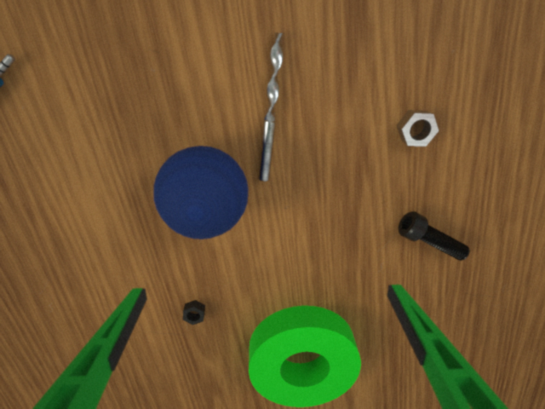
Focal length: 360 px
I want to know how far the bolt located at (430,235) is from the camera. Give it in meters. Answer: 0.201 metres
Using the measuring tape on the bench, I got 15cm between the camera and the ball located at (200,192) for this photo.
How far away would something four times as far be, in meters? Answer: 0.6 metres
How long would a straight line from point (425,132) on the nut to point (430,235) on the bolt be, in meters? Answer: 0.057 metres
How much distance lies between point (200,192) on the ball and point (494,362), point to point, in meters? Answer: 0.25 metres
